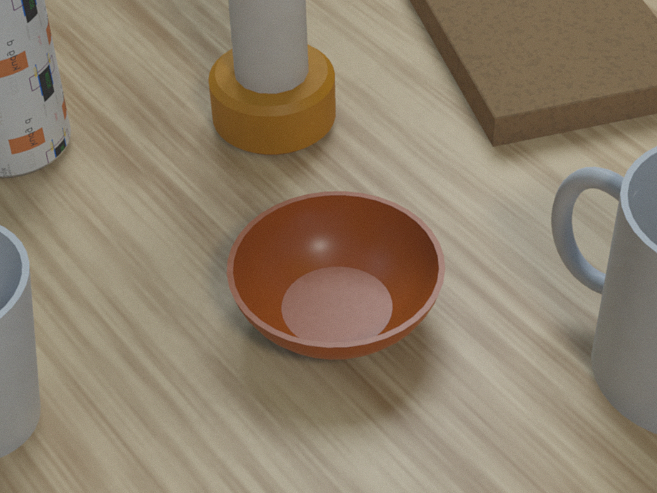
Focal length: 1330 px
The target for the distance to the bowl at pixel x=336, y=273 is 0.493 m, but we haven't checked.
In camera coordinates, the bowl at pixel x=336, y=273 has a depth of 0.678 m.
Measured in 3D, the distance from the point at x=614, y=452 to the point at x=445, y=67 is 0.293 m.
